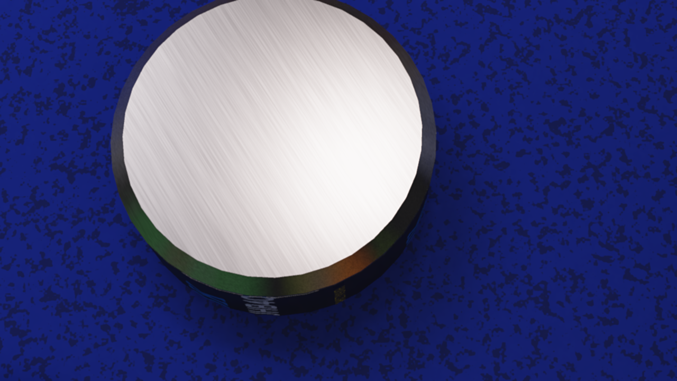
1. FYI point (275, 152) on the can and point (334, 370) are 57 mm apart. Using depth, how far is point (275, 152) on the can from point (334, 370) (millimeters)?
57 mm
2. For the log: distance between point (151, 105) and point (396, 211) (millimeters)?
62 mm
